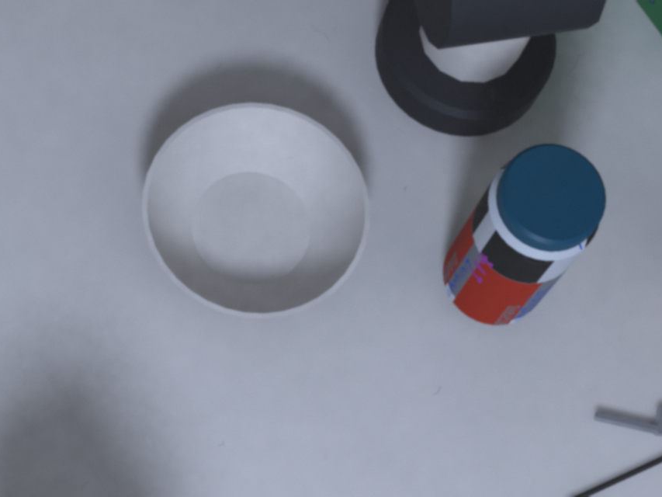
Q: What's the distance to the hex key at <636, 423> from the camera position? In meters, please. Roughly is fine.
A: approximately 1.08 metres
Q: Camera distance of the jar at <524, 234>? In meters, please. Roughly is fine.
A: approximately 0.95 metres
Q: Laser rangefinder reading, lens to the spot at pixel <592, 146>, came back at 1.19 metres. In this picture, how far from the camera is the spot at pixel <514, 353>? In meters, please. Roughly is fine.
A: approximately 1.14 metres
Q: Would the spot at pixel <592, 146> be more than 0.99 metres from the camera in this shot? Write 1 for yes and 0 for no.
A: 1
